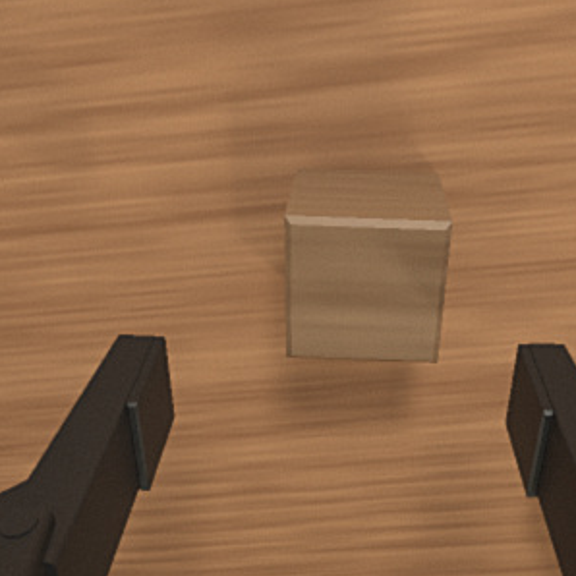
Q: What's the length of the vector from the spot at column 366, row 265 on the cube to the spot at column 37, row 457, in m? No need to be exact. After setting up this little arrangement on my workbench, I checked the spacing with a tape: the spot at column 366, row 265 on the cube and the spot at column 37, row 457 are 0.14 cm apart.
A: That 0.14 cm doesn't fit this picture. I'd estimate 0.14 meters.
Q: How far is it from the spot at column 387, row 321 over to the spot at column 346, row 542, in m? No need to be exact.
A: 0.11 meters
